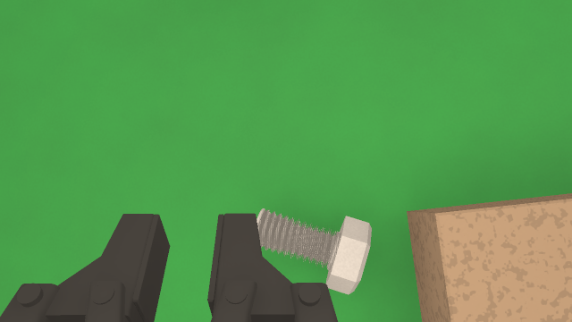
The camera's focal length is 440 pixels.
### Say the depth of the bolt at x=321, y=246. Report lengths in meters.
~0.165 meters

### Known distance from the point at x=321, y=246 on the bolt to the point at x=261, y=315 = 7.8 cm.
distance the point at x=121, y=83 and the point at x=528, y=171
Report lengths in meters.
~0.181 meters

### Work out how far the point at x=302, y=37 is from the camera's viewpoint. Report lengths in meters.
~0.195 meters

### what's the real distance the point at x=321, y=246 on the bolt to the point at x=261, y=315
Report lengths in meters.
0.078 meters

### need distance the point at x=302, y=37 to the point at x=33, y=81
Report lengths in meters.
~0.126 meters

